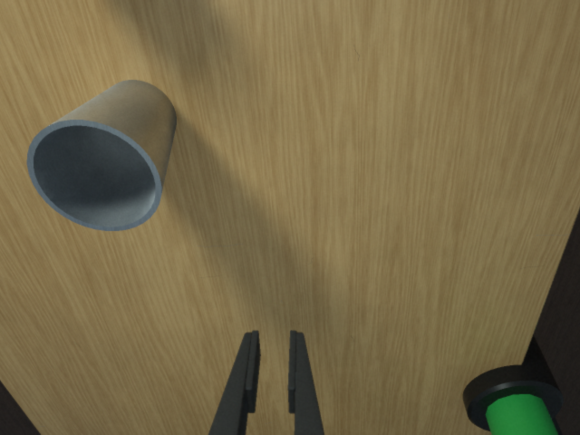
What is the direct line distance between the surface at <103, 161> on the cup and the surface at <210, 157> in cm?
6.7 centimeters
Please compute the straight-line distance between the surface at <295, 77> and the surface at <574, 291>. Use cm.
159.1 centimeters
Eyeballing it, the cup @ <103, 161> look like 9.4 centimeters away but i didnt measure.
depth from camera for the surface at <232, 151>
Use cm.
31 centimeters
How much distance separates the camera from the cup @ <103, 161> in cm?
28.3 centimeters
